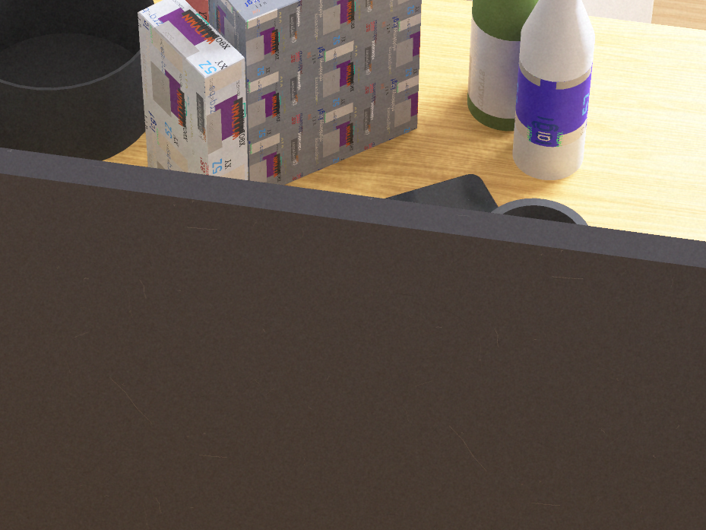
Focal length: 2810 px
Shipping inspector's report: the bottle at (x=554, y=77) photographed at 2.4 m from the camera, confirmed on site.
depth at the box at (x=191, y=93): 2.3 m
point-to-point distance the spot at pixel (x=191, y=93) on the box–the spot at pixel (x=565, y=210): 0.3 m
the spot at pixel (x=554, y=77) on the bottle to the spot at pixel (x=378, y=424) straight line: 0.7 m
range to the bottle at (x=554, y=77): 2.4 m
